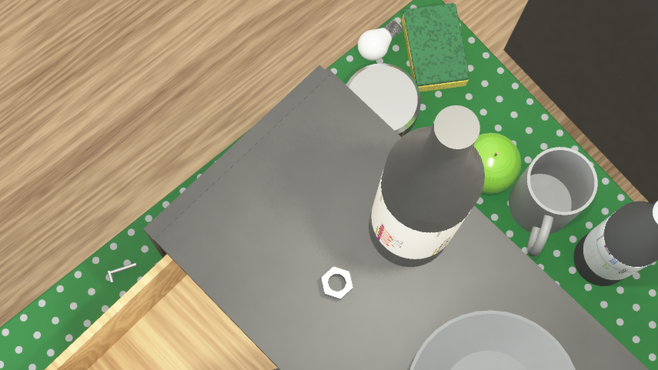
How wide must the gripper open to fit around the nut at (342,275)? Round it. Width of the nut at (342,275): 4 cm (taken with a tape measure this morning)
4 cm.

